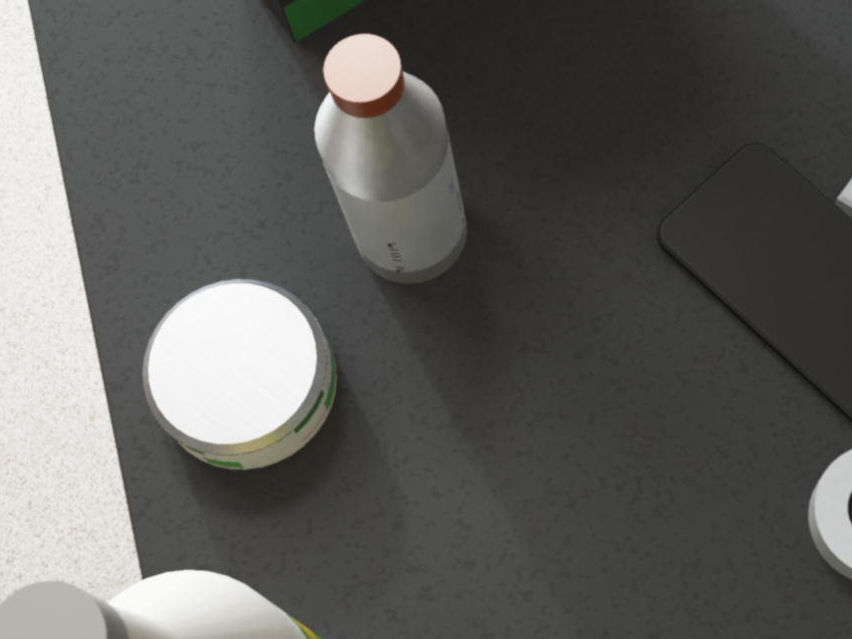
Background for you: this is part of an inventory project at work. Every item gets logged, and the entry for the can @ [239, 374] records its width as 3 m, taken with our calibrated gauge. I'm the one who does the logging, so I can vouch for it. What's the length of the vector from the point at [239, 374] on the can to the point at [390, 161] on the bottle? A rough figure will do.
approx. 5 inches
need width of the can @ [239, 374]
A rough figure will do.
About 3 inches, going by the photo. Is 3 m a typo?
